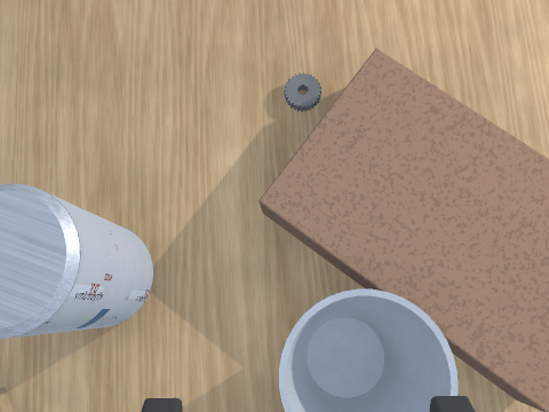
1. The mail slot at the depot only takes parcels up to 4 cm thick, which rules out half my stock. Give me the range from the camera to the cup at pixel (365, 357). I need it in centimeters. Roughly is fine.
31
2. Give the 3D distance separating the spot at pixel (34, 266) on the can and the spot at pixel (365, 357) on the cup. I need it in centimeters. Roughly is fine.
20
